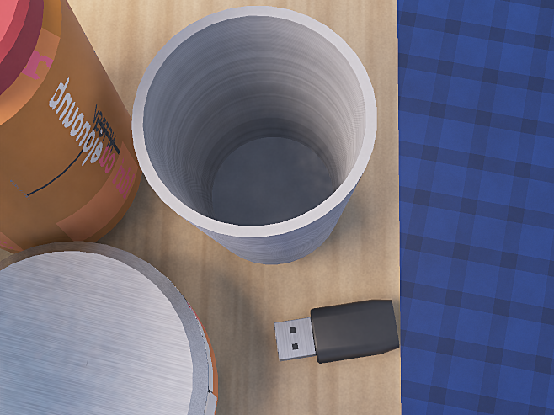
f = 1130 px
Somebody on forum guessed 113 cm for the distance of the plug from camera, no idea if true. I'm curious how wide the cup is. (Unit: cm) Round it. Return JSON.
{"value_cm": 7}
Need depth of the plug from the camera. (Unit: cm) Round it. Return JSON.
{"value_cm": 36}
